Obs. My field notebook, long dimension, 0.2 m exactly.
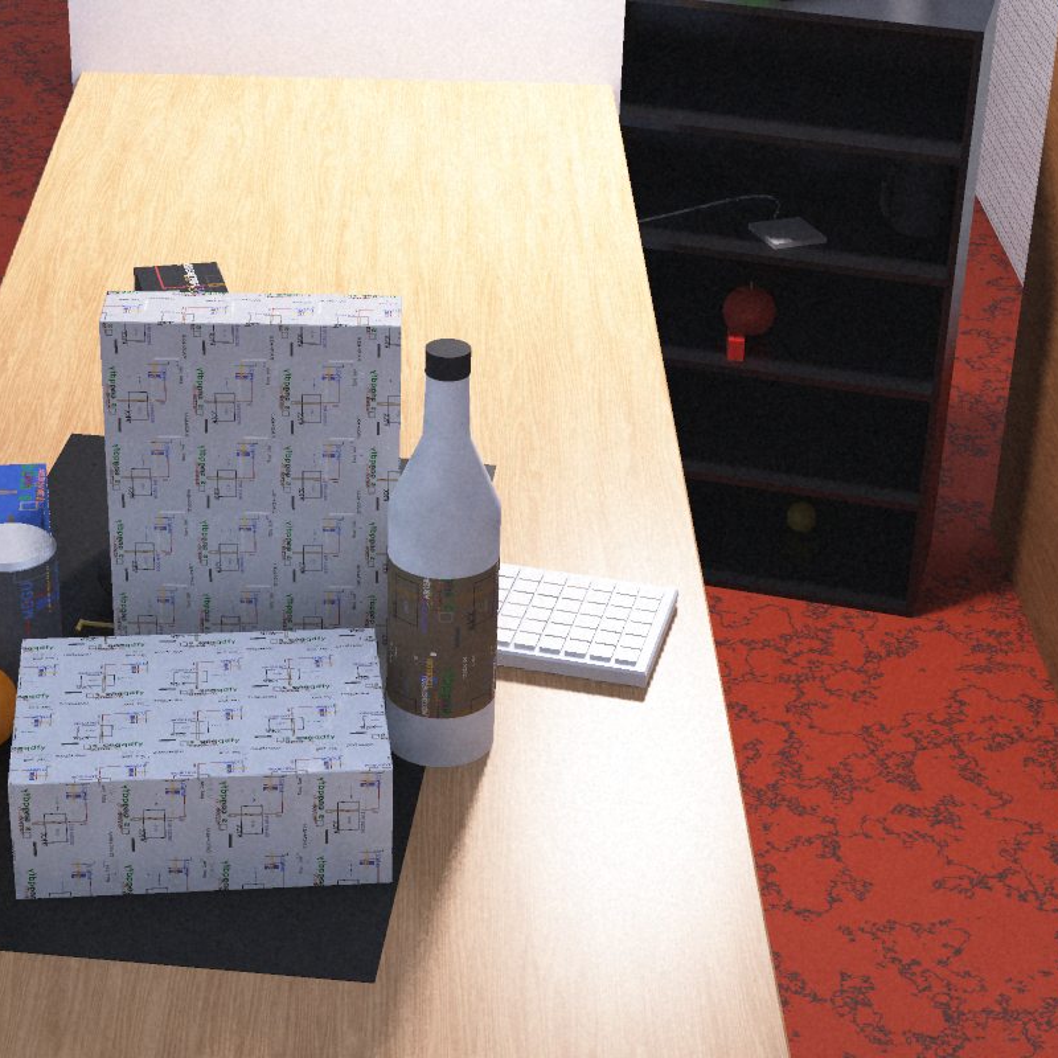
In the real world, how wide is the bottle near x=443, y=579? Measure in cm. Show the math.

Distance ≈ 170.5 cm
Edges: (387, 552), (498, 553)
Span in pixels = √((498 − 387)² + (553 − 552)²) = 111 px
Focal length ≈ 2550 px
Physical span = distance × span in pixels / focal length = 170.5 × 111 / 2550 = 7.4 cm
